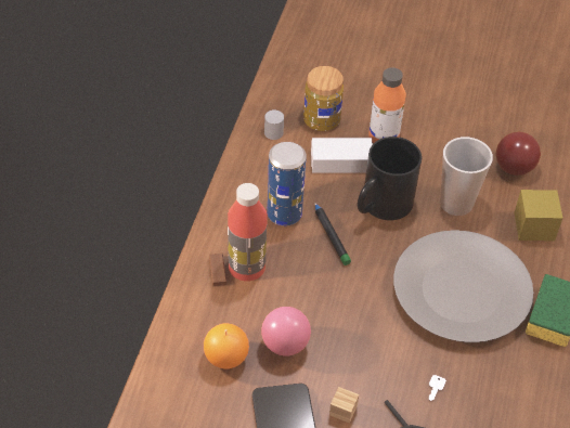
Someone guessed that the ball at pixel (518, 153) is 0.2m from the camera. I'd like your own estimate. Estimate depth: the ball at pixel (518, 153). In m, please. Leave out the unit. 1.7
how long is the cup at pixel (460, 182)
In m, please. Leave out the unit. 0.1
